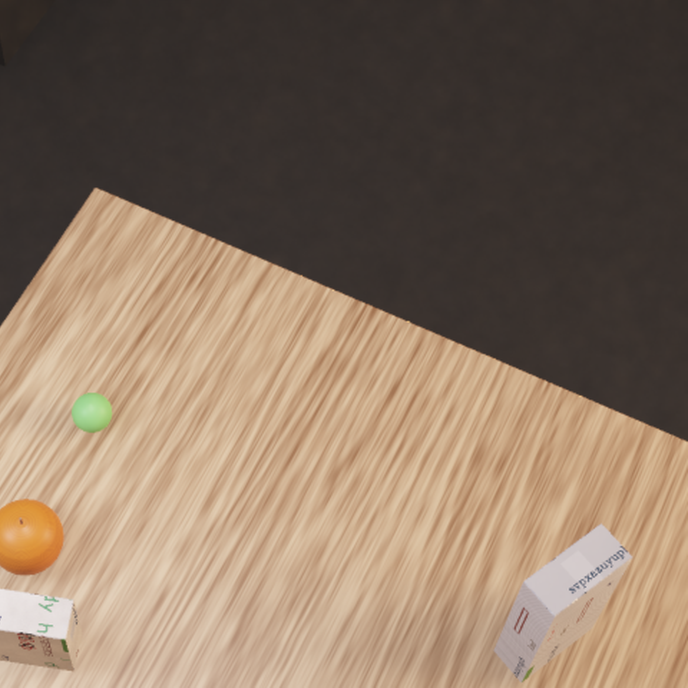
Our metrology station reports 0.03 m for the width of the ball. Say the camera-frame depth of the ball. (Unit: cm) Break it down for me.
Real span ≈ 3.0 cm (as stated)
Opposite edges: (72, 412), (111, 412)
Span in pixels = 111 − 72 = 39 px
Focal length ≈ 1600 px
Depth = focal length × real span / span in pixels = 1600 × 3.0 / 39 = 123.1 cm
